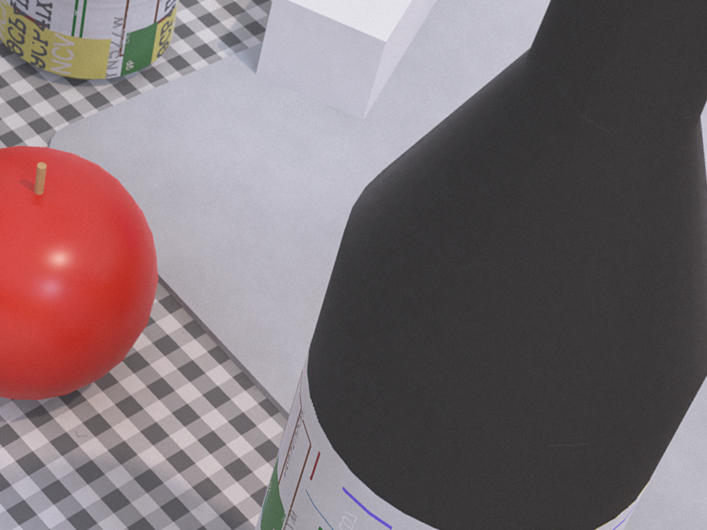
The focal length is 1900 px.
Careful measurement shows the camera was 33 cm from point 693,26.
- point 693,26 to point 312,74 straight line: 39 cm.
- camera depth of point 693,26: 33 cm.
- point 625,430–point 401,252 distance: 6 cm.
